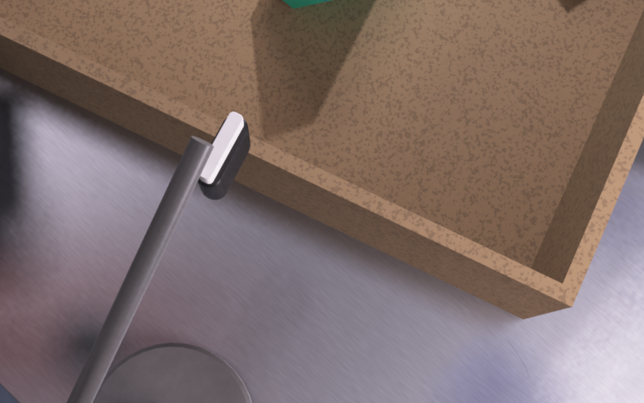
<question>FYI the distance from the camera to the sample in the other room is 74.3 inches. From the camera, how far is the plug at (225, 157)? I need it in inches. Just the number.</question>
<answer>12.4</answer>
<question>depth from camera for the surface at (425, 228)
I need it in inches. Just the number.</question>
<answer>20.3</answer>
